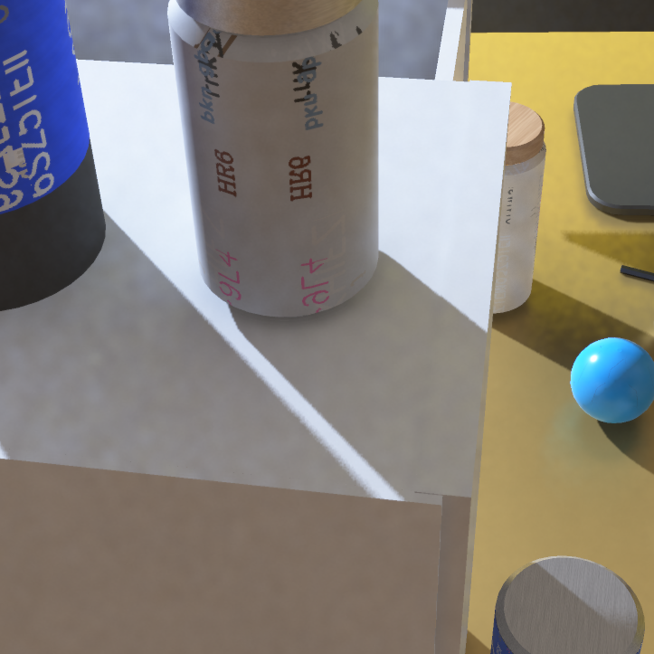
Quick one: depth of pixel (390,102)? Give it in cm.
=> 53.3 centimeters
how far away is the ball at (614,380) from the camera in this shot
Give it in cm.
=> 88.1 centimeters
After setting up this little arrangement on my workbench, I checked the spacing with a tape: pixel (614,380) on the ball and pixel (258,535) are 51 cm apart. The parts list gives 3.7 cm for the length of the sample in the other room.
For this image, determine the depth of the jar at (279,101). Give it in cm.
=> 37.9 centimeters
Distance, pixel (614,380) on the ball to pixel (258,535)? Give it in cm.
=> 51 centimeters
